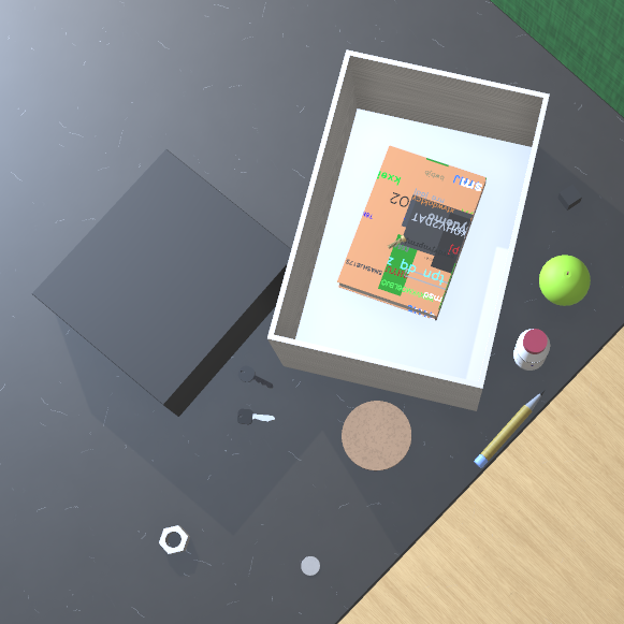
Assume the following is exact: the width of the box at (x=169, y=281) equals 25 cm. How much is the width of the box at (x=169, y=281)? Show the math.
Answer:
Actual size = 25.0 cm, as given
So the width is 25.0 cm.
